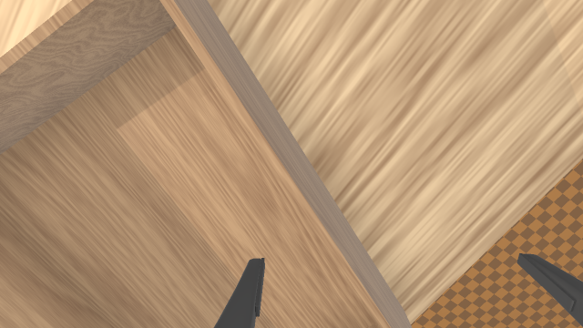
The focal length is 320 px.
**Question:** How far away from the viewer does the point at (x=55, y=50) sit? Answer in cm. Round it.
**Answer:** 13 cm.

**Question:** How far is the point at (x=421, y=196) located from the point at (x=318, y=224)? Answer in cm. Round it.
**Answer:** 13 cm.

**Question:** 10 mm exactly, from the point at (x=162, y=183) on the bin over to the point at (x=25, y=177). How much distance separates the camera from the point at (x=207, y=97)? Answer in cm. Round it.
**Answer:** 21 cm.

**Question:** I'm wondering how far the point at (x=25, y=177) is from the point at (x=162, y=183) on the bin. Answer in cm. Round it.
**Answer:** About 10 cm, going by the photo. Is 10 mm a typo?

